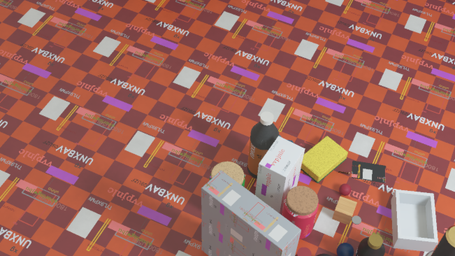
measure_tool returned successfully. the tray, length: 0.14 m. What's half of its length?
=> 0.07 m.
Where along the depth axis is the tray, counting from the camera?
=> 1.52 m.
